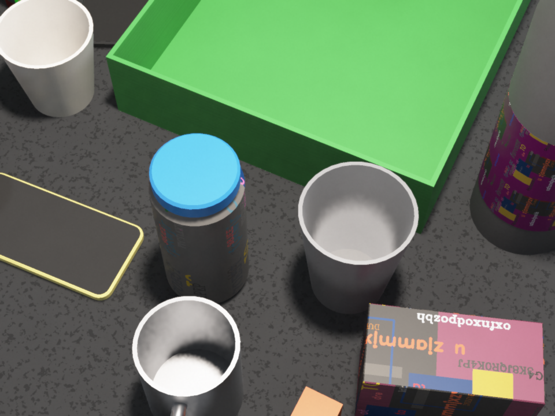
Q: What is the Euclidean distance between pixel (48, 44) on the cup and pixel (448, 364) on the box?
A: Around 470 millimeters
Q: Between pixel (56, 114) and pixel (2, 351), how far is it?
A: Around 230 millimeters
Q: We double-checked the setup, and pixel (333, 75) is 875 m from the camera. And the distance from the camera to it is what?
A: Roughly 875 millimeters. The 875 m figure must have the wrong number or unit.
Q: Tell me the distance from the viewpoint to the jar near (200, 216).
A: Around 633 millimeters
